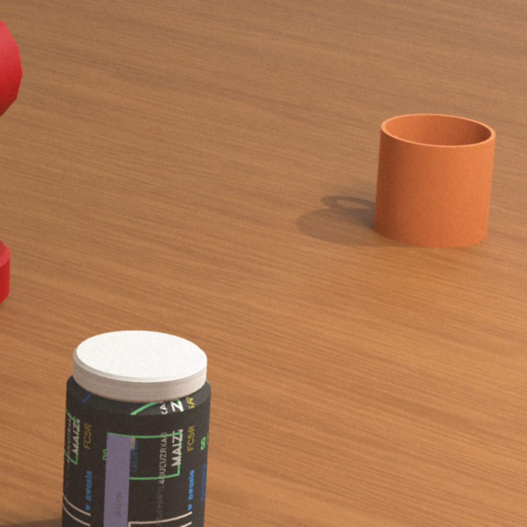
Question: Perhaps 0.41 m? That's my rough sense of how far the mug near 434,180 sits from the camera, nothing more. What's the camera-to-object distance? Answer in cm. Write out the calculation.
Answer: True size ~ 8.7 cm
Edge pixels: (377, 176), (490, 185)
Size in pixels = sqrt((490 - 377)**2 + (185 - 176)**2) = 113 px
Focal length ~ 2660 px
Depth = focal length * true size / size in pixels = 2660 * 8.7 / 113 = 204.8 cm
